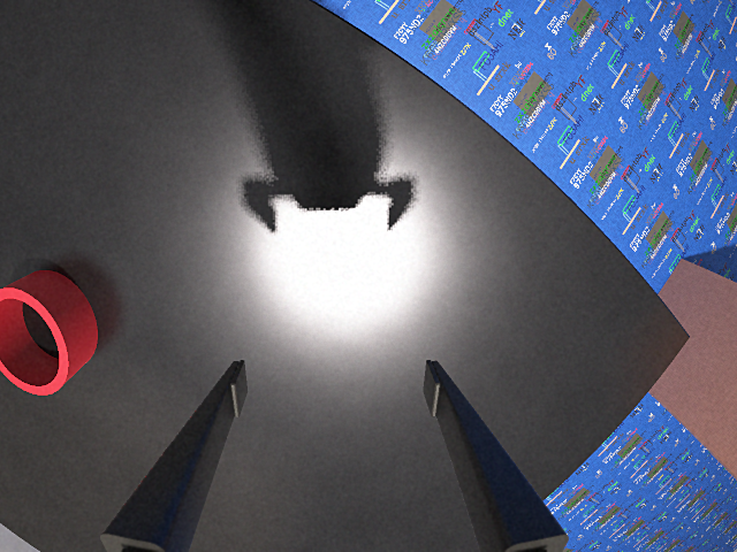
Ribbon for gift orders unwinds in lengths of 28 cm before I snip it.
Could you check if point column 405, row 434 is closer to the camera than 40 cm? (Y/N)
Y
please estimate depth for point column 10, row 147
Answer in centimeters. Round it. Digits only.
25
